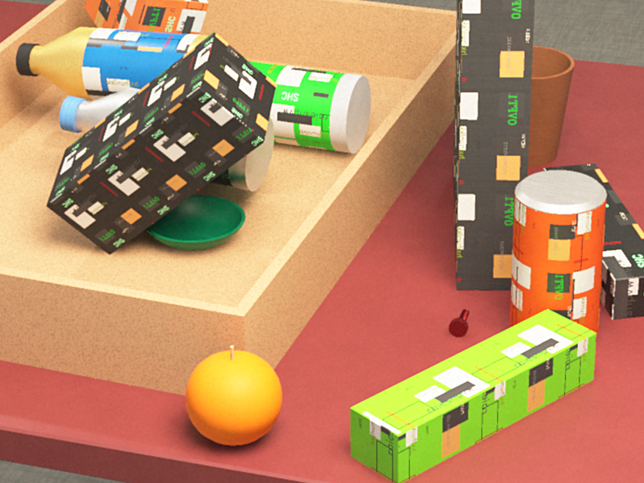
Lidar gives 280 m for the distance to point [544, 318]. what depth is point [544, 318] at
About 1.45 m, going by the photo. Is 280 m a typo?
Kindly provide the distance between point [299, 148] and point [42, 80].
0.28 m
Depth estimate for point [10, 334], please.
1.47 m
